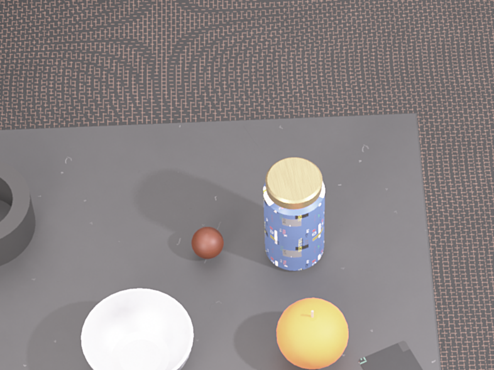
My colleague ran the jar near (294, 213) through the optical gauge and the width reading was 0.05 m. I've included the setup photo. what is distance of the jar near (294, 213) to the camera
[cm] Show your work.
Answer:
Physical size ≈ 5.0 cm (from the question)
Opposite edges: (264, 213), (323, 213)
Apparent size = 323 - 264 = 59 px
Focal length ≈ 1830 px
Depth = focal length · physical size / apparent size = 1830 · 5.0 / 59 = 155.1 cm
